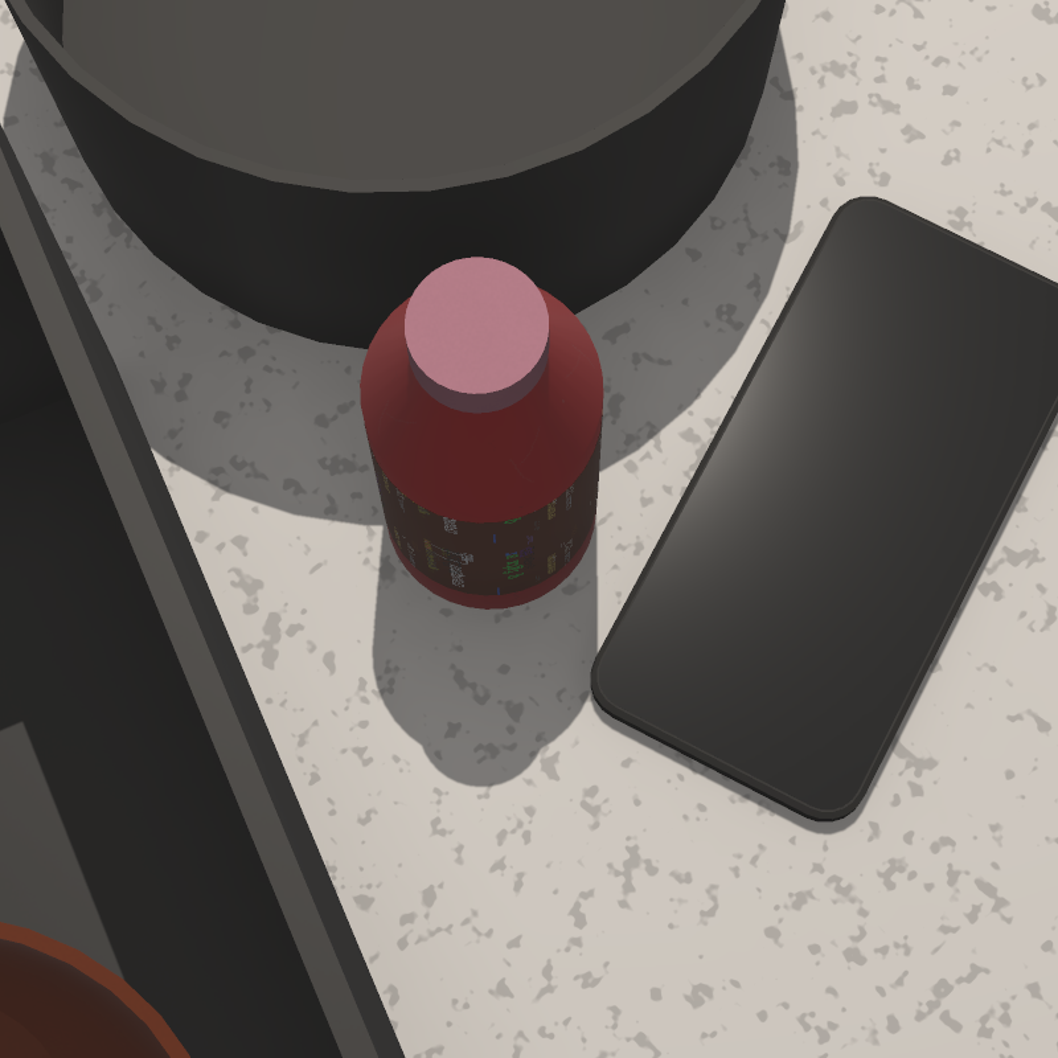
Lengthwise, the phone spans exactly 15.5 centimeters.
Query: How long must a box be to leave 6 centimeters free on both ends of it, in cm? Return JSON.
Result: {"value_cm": 27.5}
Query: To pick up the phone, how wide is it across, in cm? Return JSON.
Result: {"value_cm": 7.4}
